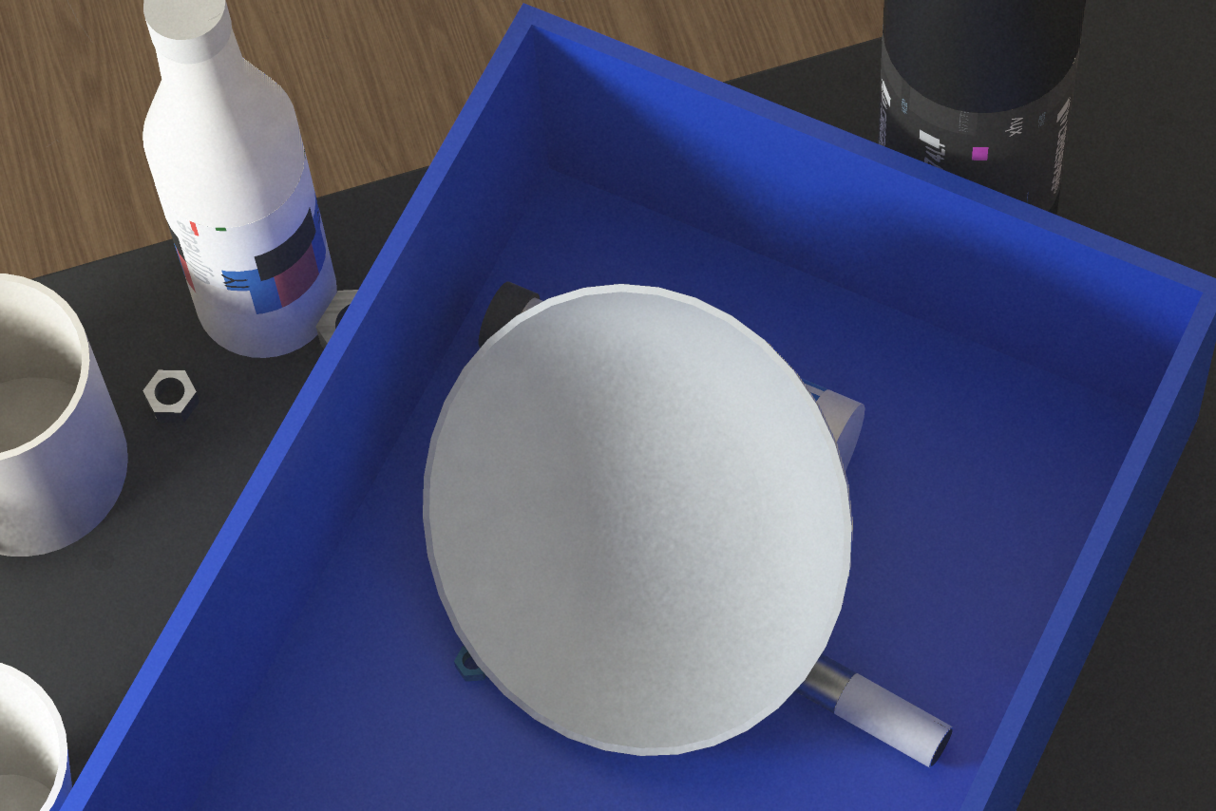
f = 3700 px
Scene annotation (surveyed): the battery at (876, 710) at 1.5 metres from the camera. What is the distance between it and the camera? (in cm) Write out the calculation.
Depth = 150.0 cm (from the question)
Answer: 150.0 cm
